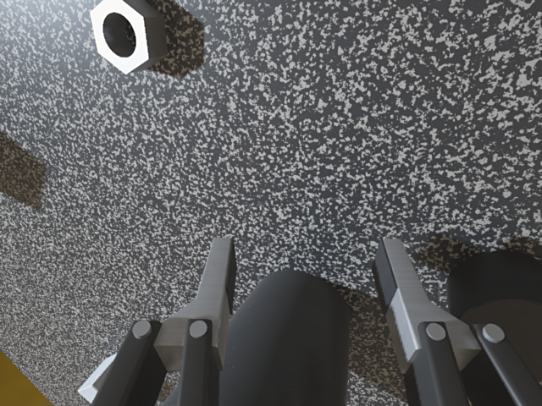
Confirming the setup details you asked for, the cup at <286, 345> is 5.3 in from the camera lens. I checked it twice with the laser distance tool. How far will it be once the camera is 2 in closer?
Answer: 3.3 in
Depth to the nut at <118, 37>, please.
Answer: 5.7 in
